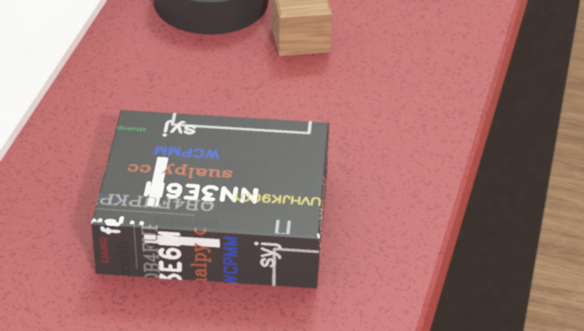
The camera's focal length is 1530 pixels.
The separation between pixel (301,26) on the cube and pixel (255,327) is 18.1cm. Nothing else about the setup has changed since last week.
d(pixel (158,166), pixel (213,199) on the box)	3.1cm
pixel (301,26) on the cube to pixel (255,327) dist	18.1cm
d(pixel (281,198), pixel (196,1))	15.9cm
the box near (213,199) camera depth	61.8cm
